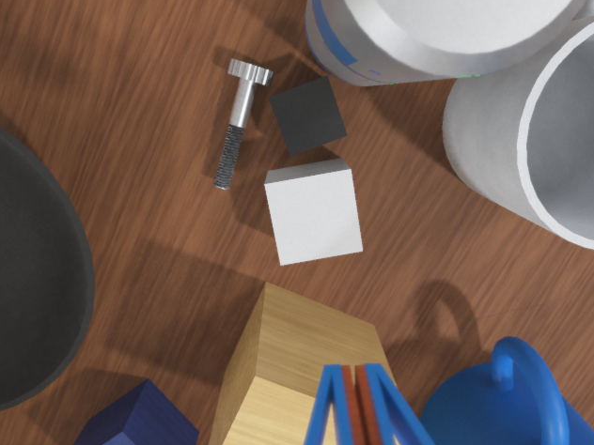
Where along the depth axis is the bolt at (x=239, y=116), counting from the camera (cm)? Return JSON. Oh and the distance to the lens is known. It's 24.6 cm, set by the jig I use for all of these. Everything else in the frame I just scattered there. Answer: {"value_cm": 24.6}
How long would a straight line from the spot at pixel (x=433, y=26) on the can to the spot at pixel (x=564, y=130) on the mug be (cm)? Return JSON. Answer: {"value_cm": 19.5}
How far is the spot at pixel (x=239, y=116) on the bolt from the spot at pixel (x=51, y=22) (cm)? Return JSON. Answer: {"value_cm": 10.5}
